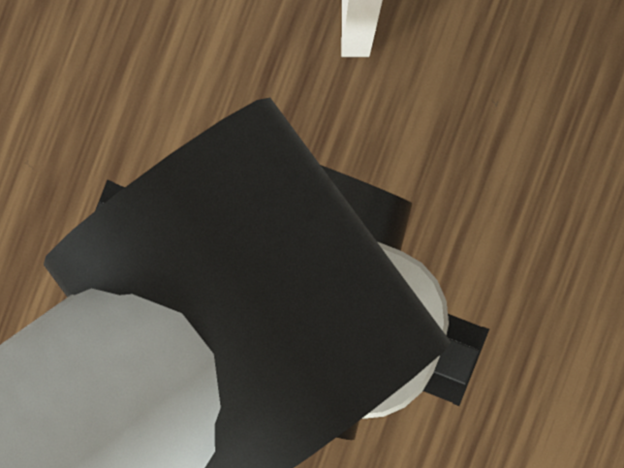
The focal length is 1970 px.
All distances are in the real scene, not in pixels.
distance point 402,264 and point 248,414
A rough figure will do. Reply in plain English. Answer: Measured in 3D, the distance from point 402,264 to point 248,414 is 16cm.
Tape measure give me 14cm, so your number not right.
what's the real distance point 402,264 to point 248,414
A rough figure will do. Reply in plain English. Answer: The 3D distance between point 402,264 and point 248,414 comes to 14cm.
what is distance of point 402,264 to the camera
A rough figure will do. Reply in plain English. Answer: The depth of point 402,264 is 53cm.
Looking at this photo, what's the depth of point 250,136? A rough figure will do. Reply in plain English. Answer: Point 250,136 sits 40cm from the camera.
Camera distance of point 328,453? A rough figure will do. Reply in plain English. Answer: The camera sees point 328,453 at a depth of 90cm.
